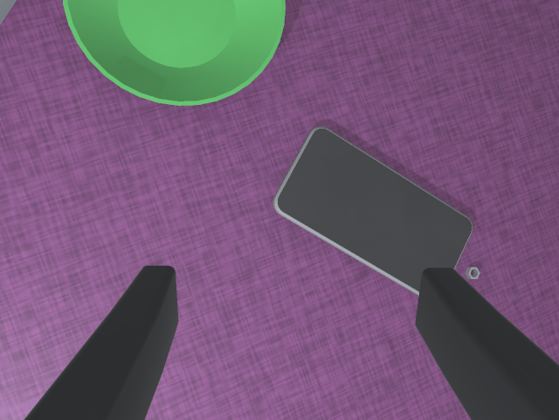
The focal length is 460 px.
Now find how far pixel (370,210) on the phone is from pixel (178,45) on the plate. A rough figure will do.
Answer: That's roughly 19 centimeters.
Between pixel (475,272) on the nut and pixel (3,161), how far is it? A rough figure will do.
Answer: 37 centimeters
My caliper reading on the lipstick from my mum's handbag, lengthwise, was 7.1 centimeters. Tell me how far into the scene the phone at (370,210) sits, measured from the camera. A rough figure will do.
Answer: Somewhere near 37 centimeters.
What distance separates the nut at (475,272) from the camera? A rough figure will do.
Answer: It's roughly 39 centimeters from the lens.
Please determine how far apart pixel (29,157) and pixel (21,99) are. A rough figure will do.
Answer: Around 4 centimeters, point to point.
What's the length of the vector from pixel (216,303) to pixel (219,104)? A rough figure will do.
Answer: 15 centimeters
